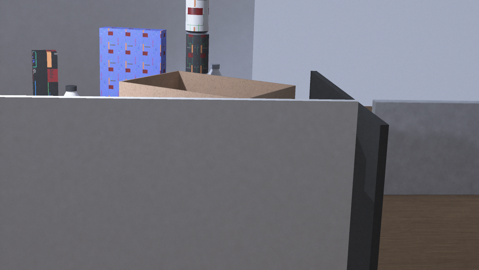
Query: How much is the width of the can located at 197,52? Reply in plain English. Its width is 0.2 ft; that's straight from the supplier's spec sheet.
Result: 0.2 ft
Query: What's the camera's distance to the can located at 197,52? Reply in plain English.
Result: Depth: 6.5 ft.
